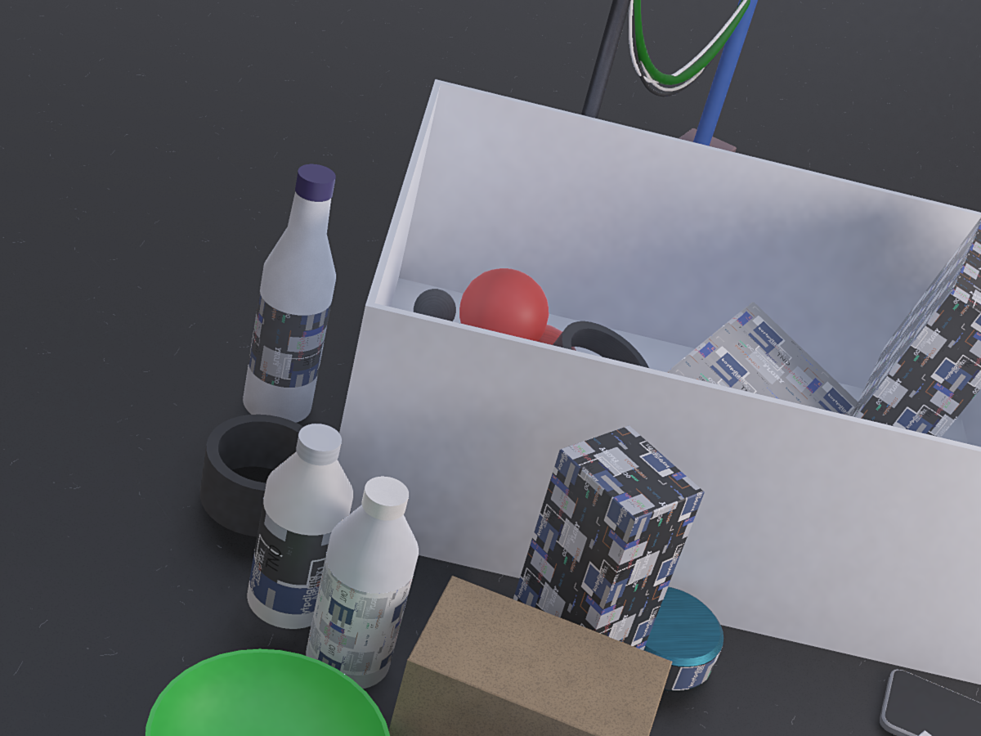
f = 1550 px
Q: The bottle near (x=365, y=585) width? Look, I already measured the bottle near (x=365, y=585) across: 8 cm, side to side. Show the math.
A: True size ~ 8.0 cm (as stated)
Answer: 8.0 cm
